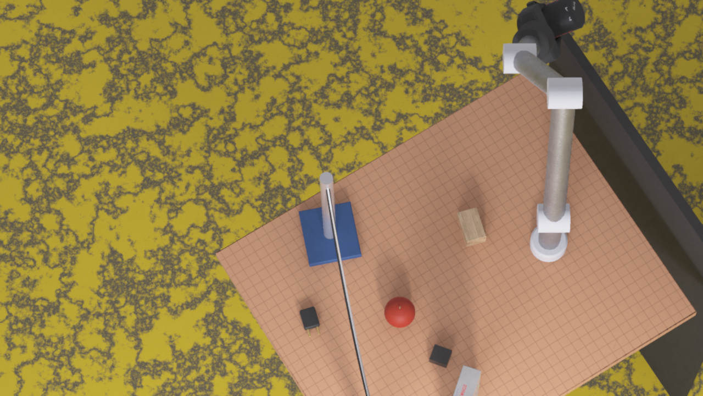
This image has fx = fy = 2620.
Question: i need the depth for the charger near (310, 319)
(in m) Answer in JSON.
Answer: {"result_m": 5.19}

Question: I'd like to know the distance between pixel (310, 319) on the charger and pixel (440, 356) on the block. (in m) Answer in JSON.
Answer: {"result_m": 0.27}

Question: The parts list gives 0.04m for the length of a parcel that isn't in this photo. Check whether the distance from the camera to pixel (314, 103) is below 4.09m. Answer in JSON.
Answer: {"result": false}

